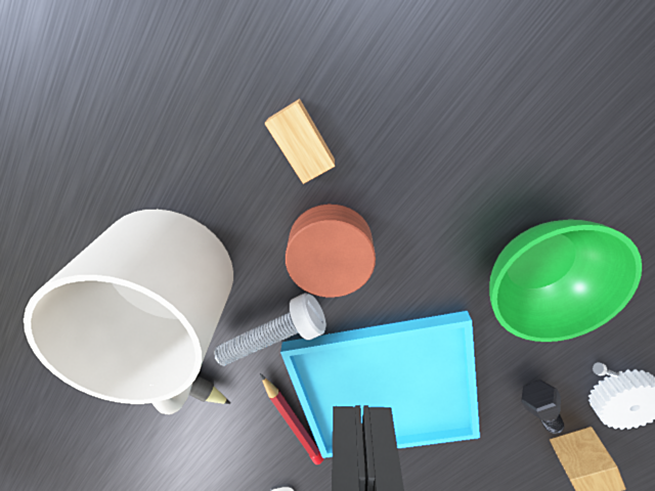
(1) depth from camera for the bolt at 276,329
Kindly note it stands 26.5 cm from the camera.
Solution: Based on your figure, 26.5 cm.
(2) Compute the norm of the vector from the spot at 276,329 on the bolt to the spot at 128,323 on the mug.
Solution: 10.3 cm
